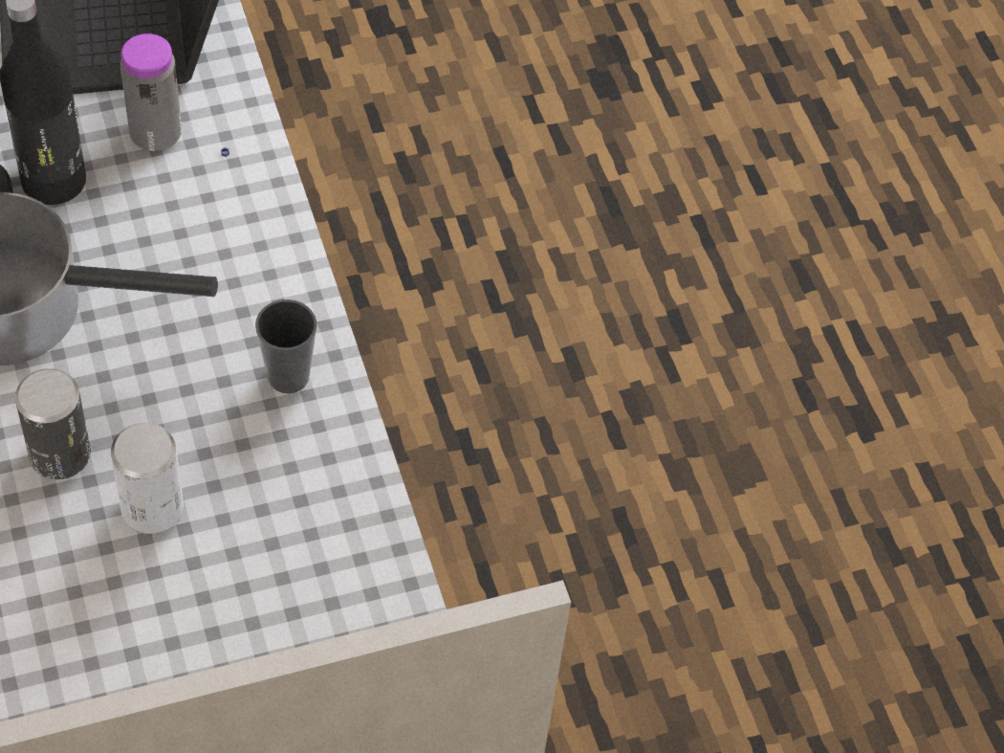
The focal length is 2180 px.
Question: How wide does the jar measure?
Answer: Approximately 0.06 meters.

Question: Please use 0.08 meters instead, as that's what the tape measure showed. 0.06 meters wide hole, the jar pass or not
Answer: No.

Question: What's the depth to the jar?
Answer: Approximately 3.31 meters.

